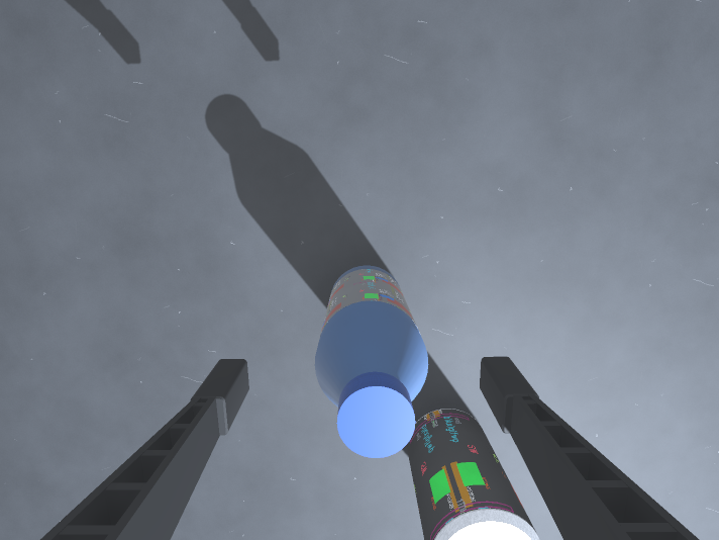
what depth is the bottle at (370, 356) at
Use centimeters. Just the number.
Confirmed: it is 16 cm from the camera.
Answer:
16
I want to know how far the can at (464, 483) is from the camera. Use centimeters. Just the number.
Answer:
22.8
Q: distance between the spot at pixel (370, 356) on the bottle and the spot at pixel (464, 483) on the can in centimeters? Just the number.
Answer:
11.7
